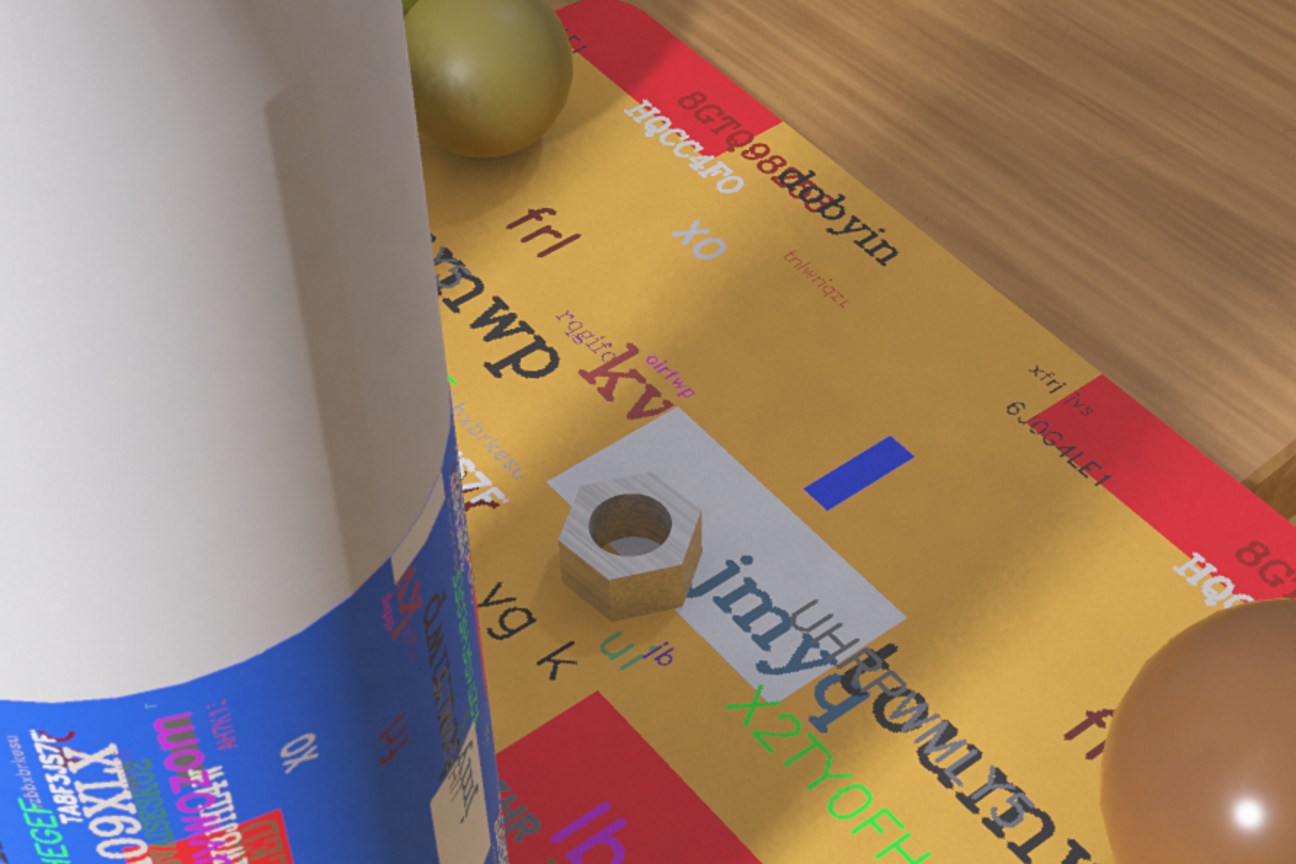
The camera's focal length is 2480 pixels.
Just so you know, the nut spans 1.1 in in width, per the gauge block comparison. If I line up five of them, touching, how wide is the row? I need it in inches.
5.5
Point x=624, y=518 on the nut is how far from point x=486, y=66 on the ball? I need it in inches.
4.6
